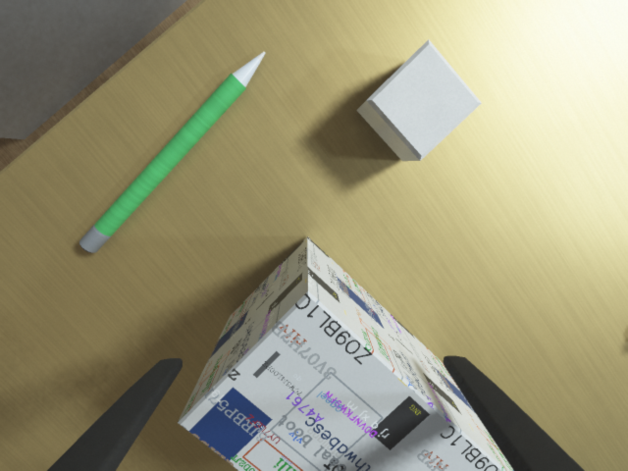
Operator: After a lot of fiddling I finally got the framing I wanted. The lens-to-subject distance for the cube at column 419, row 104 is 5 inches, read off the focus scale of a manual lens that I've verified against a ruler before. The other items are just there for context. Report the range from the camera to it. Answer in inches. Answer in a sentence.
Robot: Relative to the camera, the cube at column 419, row 104 sits at a depth of 5 inches.
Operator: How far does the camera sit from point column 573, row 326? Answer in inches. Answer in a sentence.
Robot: The distance between the lens and point column 573, row 326 is 7 inches.
